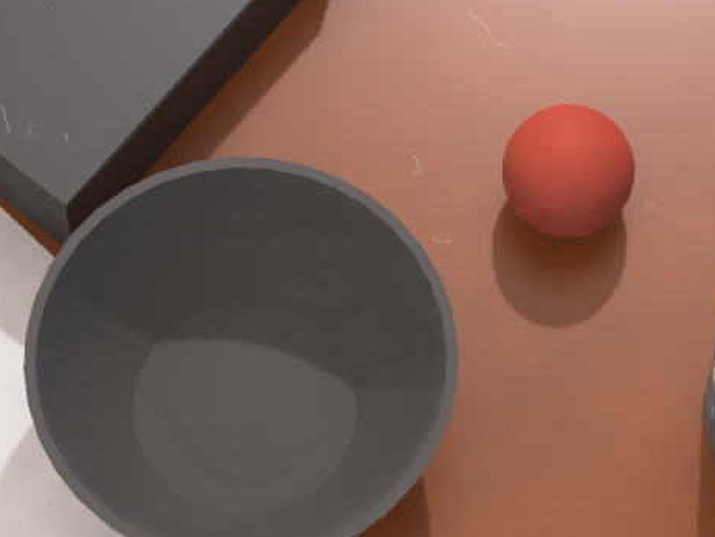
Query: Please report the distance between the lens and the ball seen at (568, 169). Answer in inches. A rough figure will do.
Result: 48
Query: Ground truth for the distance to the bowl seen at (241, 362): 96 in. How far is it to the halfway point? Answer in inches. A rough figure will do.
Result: 48
